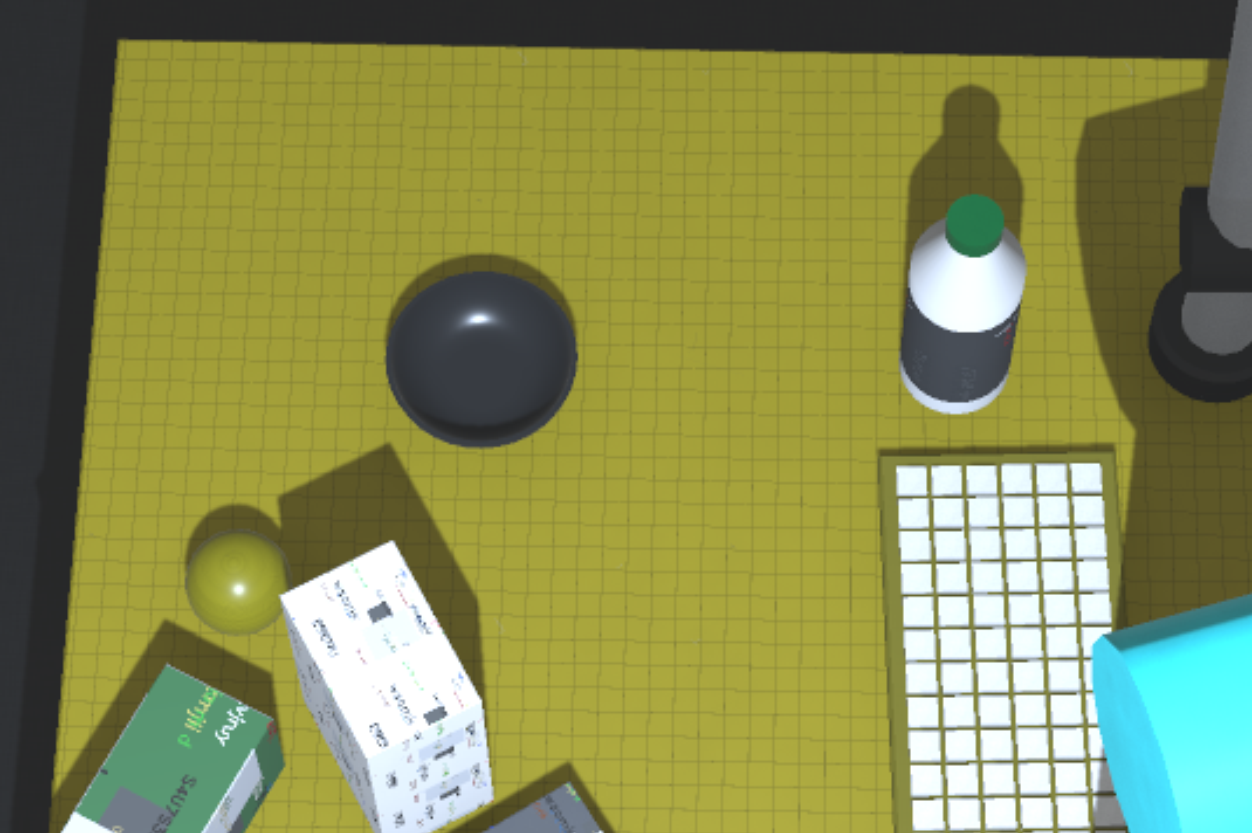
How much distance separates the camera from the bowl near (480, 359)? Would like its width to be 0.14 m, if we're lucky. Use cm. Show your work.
Real span ≈ 10.1 cm
Edge pixels: (417, 424), (546, 295)
Span in the image = √((546 - 417)² + (424 - 295)²) = 182 px
Focal length ≈ 4170 px
Depth = focal length × real span / span in the image = 4170 × 10.1 / 182 = 231.4 cm
